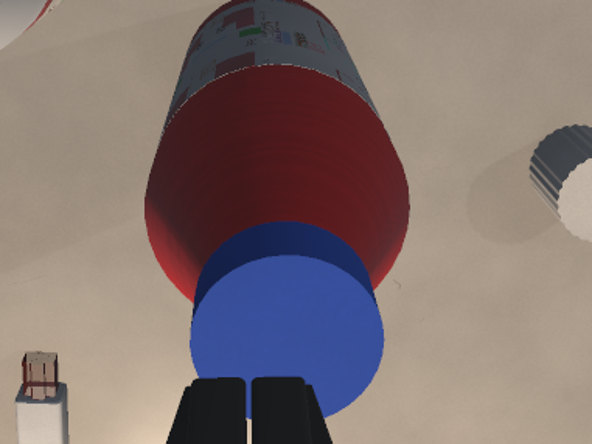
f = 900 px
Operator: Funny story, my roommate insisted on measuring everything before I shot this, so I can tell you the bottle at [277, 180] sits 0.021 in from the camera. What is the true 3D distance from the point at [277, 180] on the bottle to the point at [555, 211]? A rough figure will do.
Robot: 6 in
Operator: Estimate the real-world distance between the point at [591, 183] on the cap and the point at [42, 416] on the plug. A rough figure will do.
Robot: 8 in
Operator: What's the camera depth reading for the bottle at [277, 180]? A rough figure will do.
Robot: Roughly 6 in. The 0.021 in figure must have the wrong number or unit.
